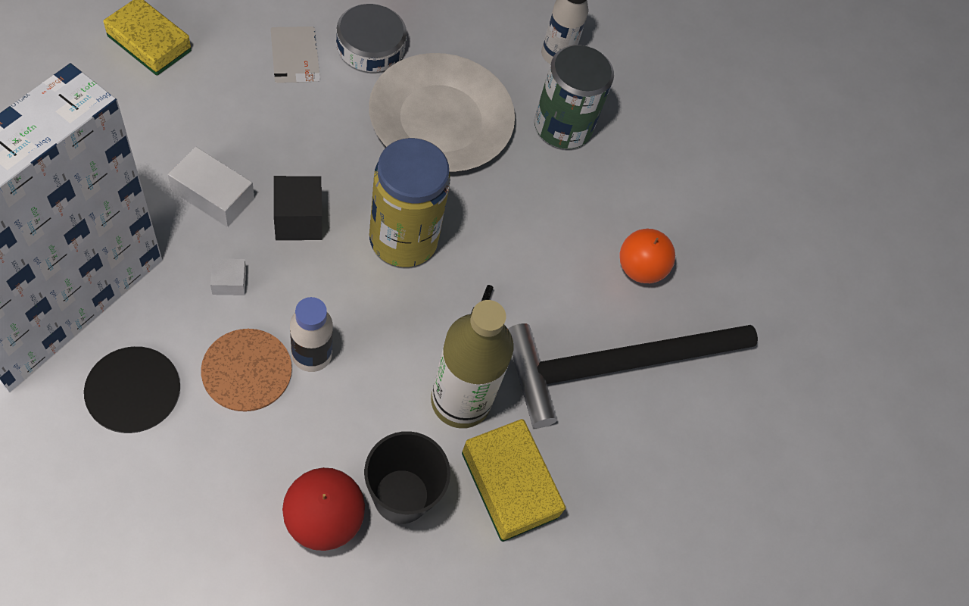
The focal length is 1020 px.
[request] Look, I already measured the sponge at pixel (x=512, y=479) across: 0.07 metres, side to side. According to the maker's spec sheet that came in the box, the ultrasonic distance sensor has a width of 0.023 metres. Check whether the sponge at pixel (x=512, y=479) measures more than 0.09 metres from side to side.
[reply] no
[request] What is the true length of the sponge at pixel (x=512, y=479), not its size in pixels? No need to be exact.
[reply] 0.1 metres
